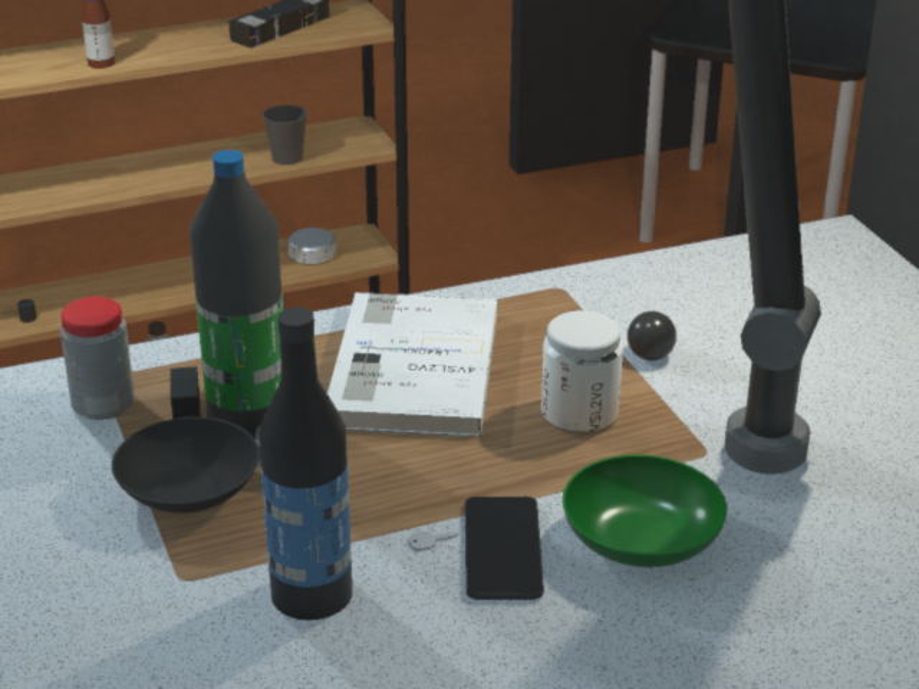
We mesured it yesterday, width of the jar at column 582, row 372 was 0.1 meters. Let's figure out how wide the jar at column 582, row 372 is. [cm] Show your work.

True size = 10.0 cm, as given
So the width is 10.0 cm.
